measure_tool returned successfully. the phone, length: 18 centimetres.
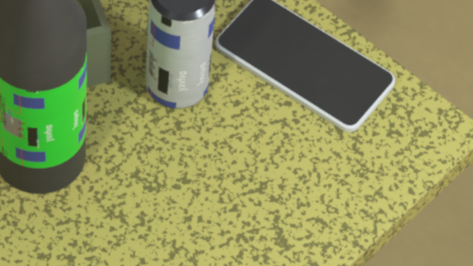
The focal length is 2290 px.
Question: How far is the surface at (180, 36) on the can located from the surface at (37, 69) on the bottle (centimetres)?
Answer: 19

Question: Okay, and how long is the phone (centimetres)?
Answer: 18

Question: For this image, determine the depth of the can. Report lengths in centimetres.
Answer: 226

